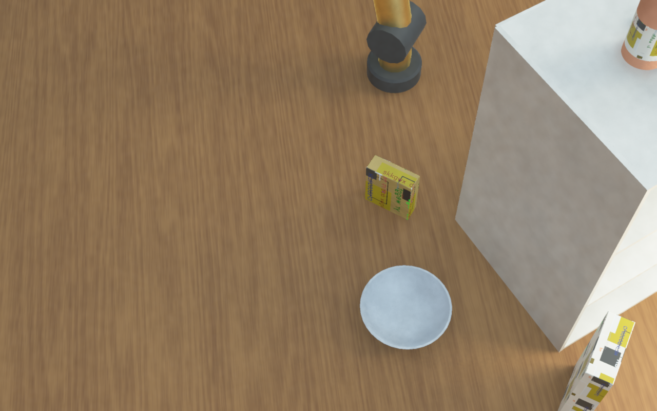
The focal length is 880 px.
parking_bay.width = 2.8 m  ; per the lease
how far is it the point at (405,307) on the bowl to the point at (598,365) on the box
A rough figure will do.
0.33 m
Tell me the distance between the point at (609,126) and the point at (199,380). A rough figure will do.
0.67 m
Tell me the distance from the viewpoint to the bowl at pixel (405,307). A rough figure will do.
1.31 m
